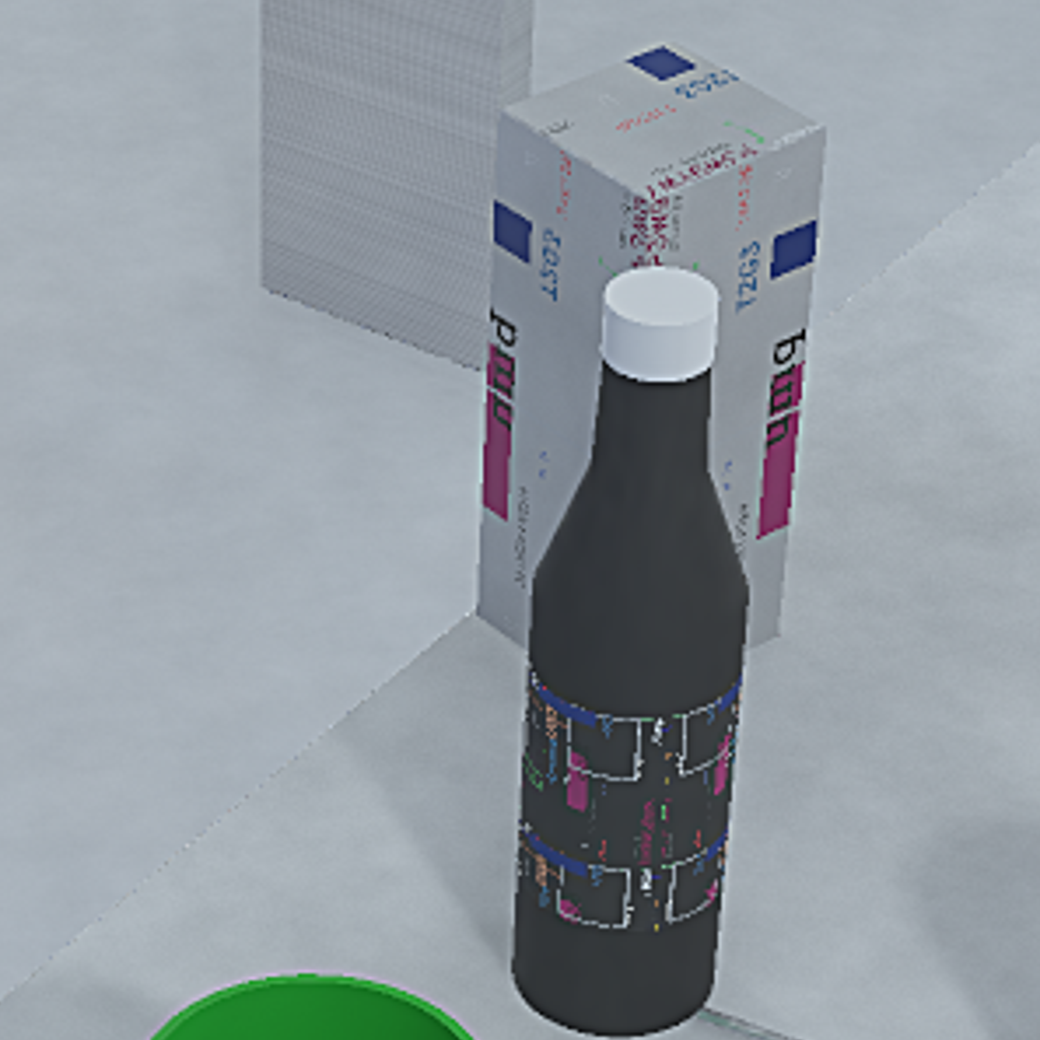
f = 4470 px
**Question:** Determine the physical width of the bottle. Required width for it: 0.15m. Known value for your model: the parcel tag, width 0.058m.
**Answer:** 0.06m.

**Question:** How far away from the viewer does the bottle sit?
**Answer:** 1.22m.

